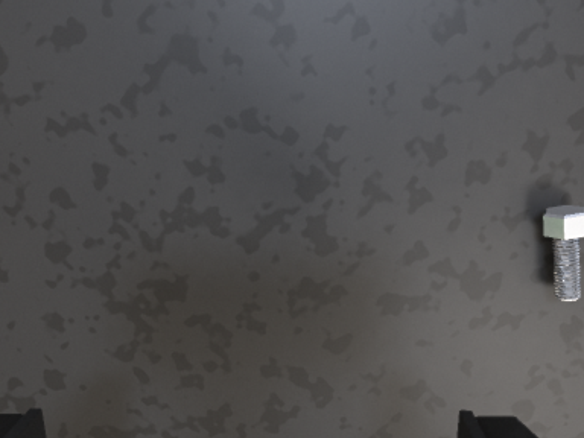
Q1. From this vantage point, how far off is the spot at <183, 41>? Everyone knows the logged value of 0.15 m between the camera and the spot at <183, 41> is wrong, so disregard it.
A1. 0.114 m

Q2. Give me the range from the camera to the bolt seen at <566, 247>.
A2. 0.117 m

